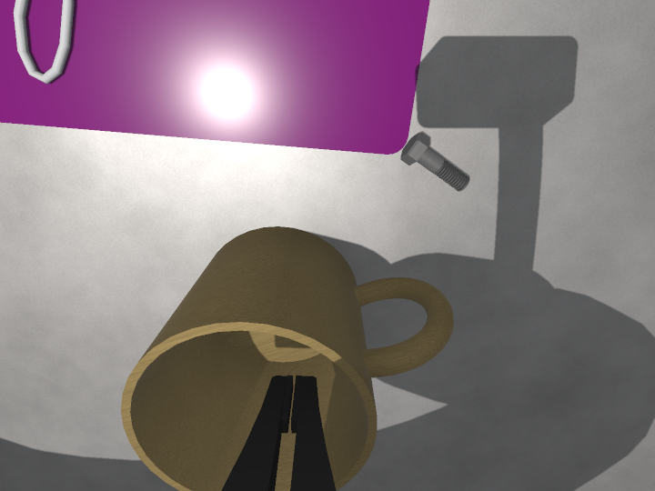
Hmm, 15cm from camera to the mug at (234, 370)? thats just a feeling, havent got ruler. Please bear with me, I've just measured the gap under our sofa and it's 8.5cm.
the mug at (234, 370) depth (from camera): 19.1cm
